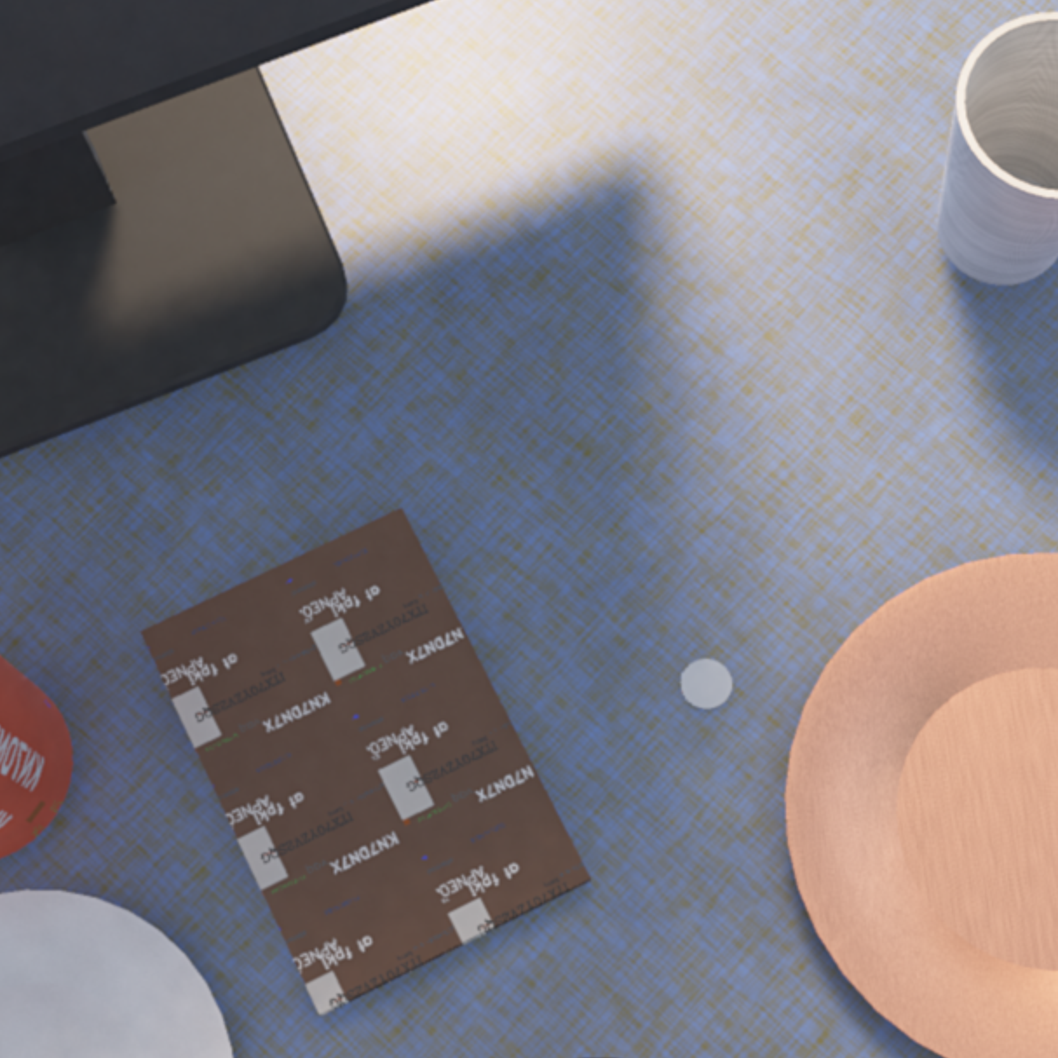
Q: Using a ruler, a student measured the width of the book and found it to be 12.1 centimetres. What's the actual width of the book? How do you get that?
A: Real size ≈ 12.1 cm, as given
Answer: 12.1 cm
